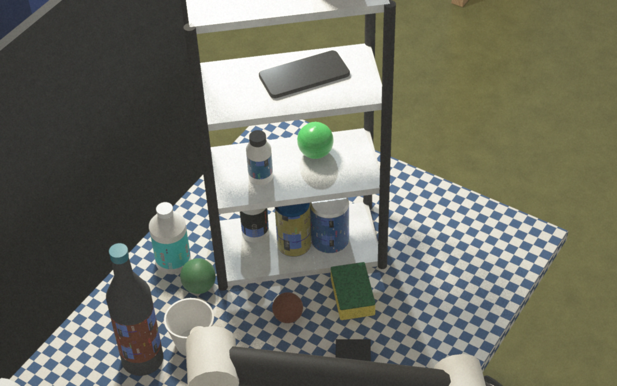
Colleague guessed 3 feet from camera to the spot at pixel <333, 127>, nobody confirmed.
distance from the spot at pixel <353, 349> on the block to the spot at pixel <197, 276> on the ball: 1 foot
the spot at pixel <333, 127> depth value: 11 feet
